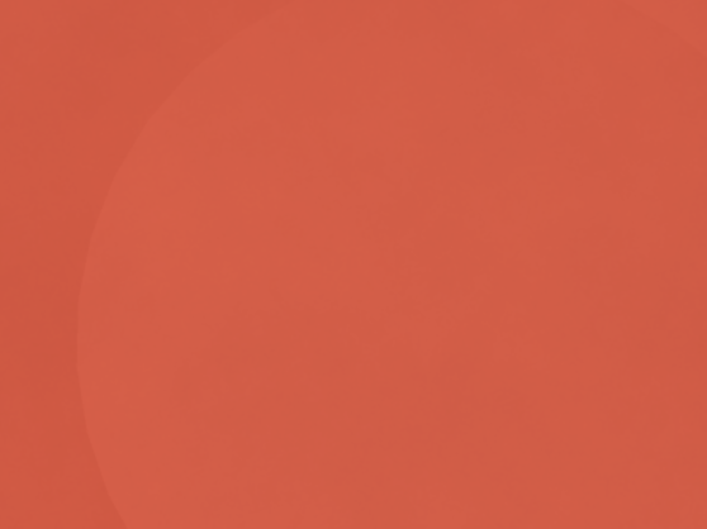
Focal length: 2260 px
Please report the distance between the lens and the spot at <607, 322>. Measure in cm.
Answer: About 40.5 centimeters
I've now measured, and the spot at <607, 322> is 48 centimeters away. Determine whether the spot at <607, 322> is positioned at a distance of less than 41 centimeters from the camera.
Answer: No
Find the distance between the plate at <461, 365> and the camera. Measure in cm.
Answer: About 48 centimeters
